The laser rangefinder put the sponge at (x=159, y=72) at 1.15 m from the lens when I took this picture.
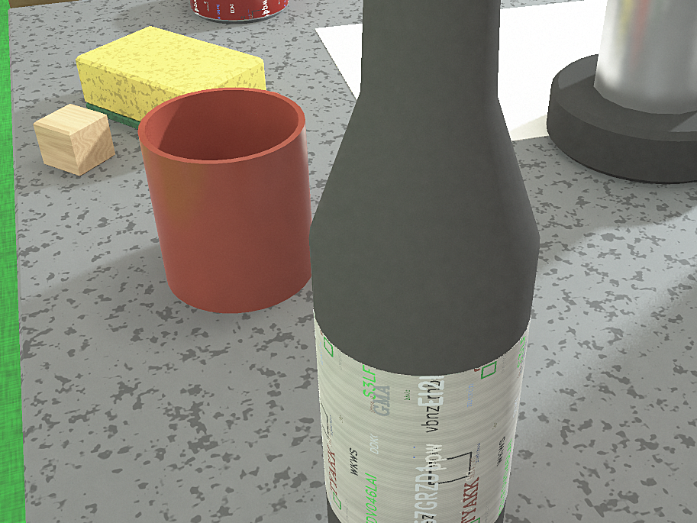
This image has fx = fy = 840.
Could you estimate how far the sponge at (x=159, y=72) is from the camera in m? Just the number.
1.15
